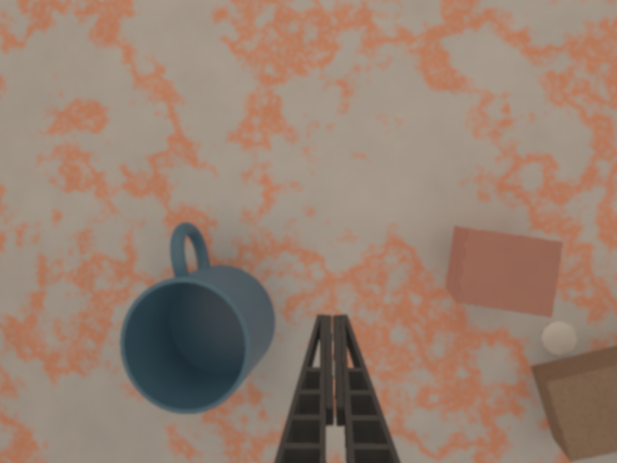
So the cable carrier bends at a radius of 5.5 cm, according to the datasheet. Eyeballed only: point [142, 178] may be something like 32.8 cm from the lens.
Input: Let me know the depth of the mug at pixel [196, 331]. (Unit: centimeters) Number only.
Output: 40.4
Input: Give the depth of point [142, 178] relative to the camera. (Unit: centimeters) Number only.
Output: 40.9
